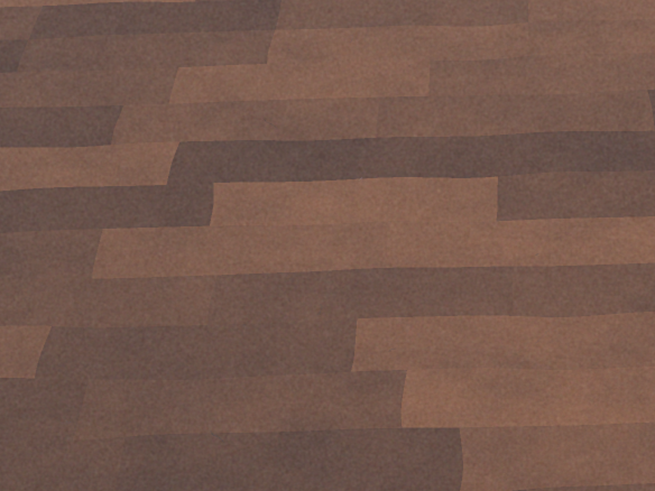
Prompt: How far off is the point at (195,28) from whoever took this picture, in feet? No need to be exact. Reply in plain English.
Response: About 5 feet from the camera.

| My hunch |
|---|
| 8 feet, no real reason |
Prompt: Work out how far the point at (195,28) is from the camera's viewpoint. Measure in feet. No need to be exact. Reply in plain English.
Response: The camera is 5 feet from the point at (195,28).

